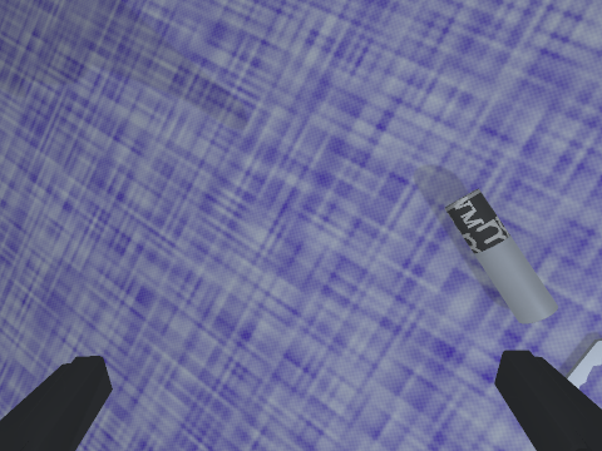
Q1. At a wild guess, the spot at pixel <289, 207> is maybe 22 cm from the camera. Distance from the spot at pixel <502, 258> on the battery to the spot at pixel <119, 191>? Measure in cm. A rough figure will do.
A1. 23 cm.

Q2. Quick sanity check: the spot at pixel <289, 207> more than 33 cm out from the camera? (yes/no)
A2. No.

